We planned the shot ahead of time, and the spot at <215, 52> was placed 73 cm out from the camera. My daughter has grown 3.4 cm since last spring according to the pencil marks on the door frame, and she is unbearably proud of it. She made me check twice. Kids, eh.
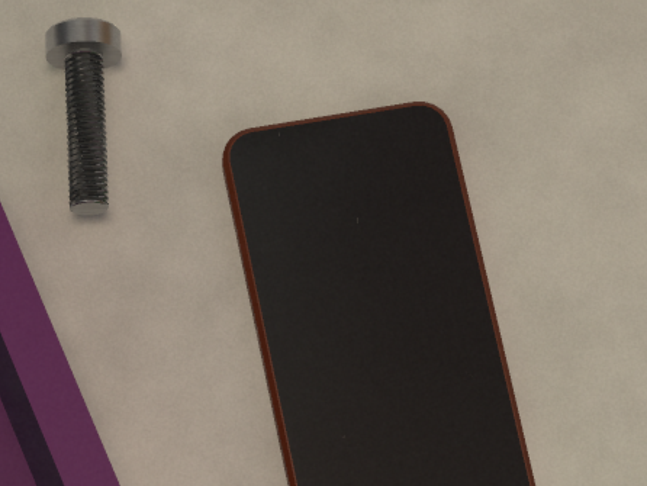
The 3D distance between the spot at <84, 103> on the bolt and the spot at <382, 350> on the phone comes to 8.6 cm.
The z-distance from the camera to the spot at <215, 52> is 73 cm.
